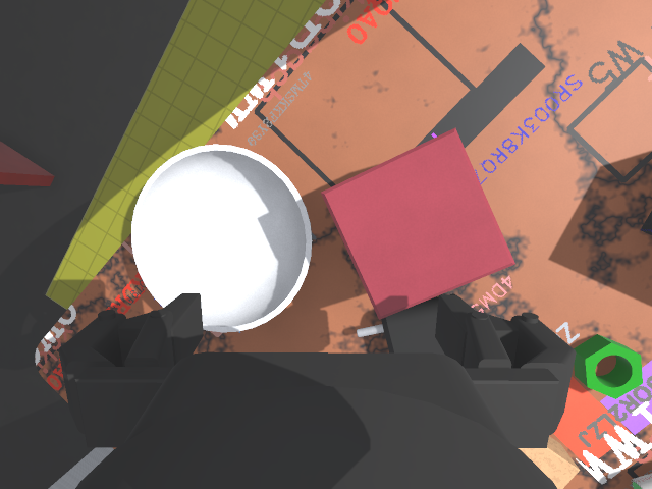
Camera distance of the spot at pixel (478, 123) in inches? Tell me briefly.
Depth: 8.2 inches.
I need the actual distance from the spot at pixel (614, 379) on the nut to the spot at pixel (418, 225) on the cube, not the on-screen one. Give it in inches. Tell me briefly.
5.7 inches
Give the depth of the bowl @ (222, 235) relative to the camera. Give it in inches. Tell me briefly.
Depth: 9 inches.
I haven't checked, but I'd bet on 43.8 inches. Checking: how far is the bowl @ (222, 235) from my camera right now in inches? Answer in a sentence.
The depth is 9 inches.
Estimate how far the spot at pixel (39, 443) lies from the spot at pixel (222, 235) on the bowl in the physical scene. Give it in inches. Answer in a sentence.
The distance is about 65.9 inches.
